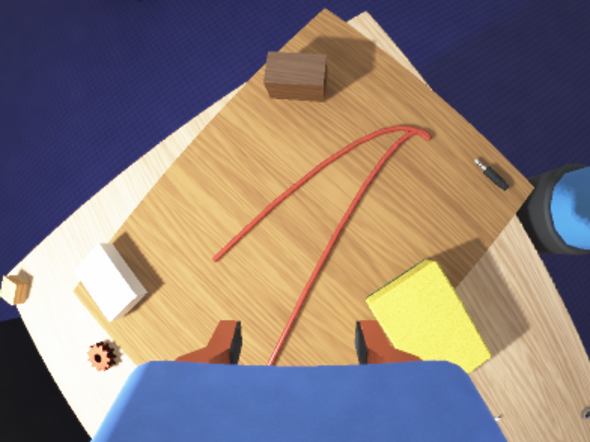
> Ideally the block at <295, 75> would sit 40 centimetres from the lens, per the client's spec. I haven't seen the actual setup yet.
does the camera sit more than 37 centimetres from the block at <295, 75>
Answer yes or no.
No
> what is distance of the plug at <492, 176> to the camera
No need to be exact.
32 centimetres
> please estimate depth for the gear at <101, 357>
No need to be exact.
34 centimetres
